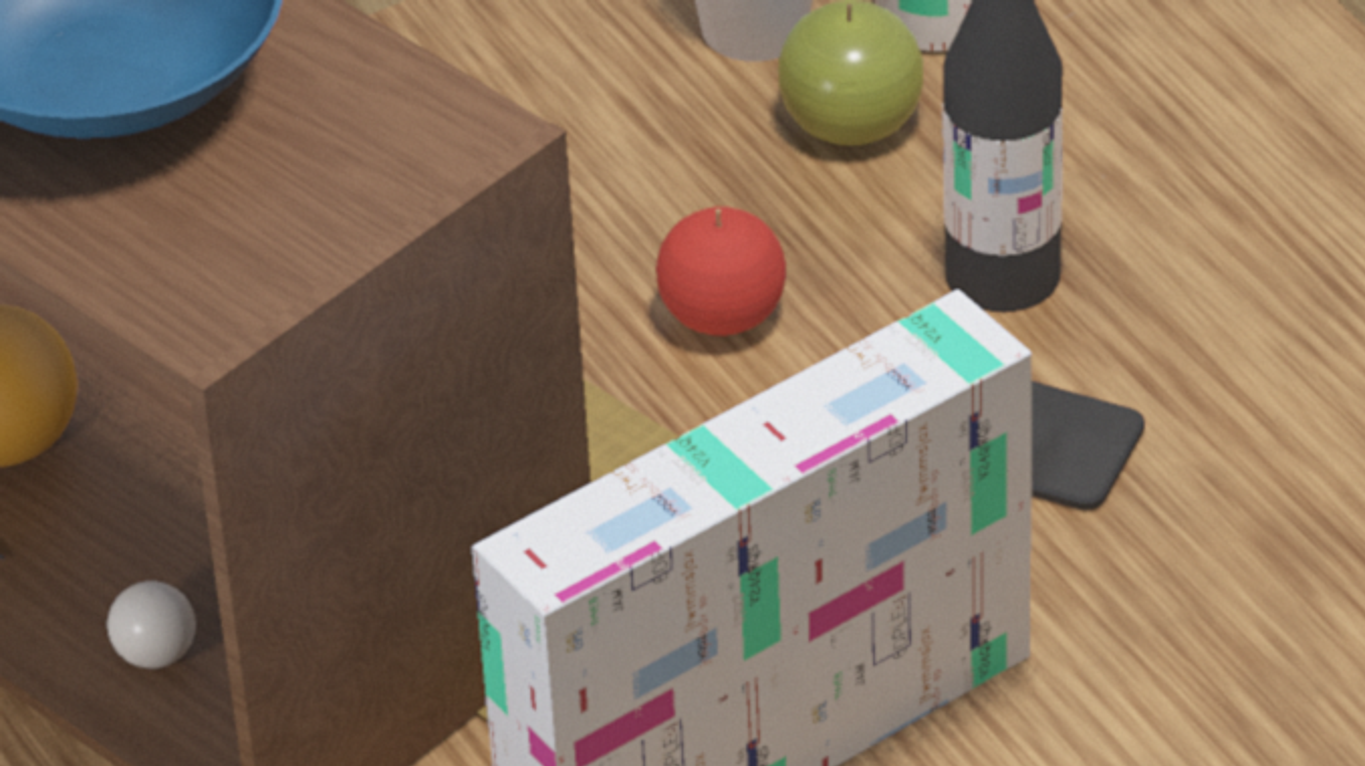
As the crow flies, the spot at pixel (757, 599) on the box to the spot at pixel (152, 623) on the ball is 0.31 m.
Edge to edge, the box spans 0.29 m.
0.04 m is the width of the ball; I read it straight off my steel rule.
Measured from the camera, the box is 2.64 m away.
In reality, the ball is 0.04 m wide.
